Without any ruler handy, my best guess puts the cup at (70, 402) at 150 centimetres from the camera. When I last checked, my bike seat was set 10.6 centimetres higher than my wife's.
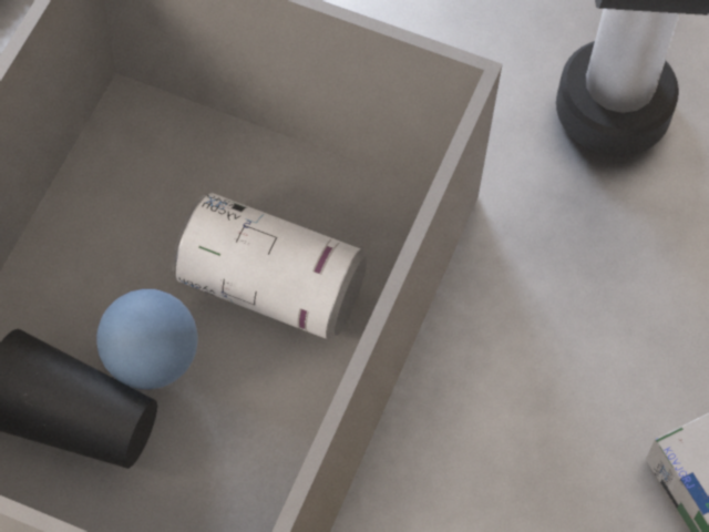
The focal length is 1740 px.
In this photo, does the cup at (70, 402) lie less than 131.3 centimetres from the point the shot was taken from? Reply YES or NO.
YES
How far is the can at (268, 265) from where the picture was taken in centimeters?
117.1 centimetres
